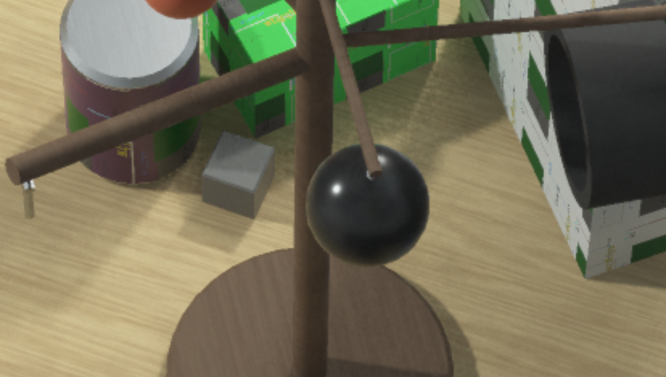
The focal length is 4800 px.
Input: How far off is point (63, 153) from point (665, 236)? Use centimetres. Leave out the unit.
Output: 49
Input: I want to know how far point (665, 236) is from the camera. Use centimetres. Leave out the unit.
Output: 259
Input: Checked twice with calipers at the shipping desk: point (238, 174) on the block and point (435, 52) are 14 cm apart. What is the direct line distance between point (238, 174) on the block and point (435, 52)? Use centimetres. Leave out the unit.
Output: 14
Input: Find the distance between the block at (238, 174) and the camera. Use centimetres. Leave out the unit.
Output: 255
